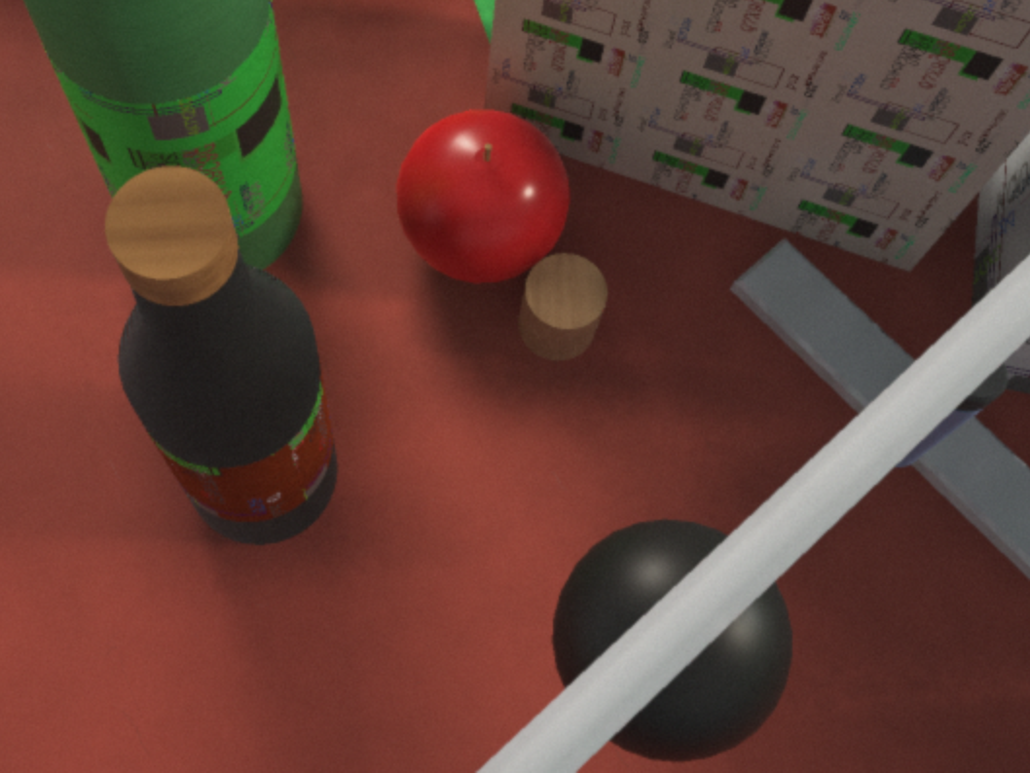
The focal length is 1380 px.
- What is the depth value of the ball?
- Depth: 304 mm.
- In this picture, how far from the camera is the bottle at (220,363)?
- Estimated at 379 mm.
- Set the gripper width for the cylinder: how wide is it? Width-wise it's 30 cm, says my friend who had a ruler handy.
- Roughly 30 mm. The 30 cm figure must have the wrong number or unit.
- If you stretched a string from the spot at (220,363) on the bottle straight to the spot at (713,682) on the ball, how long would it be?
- About 156 mm.
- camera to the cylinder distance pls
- The camera is 533 mm from the cylinder.
